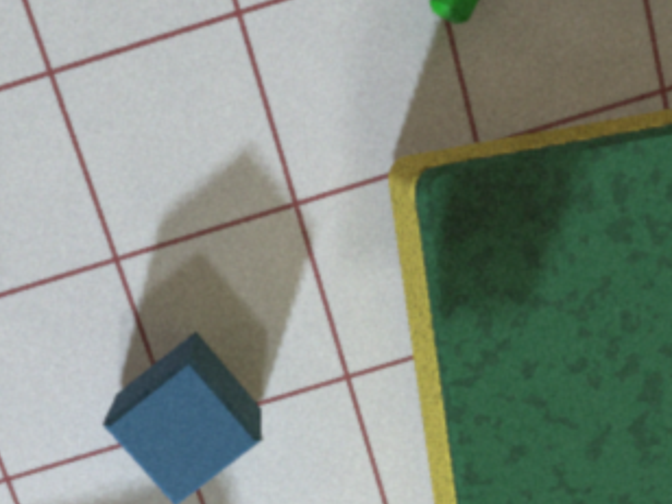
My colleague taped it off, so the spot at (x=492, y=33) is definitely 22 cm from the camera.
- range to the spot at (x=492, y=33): 22 cm
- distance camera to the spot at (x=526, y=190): 17.9 cm
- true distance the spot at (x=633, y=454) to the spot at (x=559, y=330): 3.1 cm
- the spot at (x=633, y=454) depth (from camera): 19 cm
